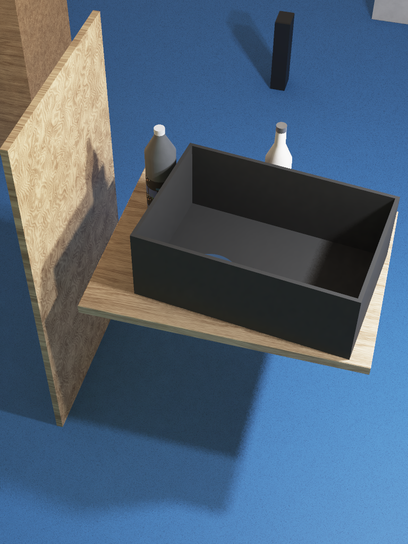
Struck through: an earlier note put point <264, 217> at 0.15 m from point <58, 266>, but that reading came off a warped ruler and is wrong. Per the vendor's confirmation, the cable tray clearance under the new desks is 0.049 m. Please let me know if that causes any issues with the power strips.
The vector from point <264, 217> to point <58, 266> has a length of 0.6 m.
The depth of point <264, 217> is 2.57 m.
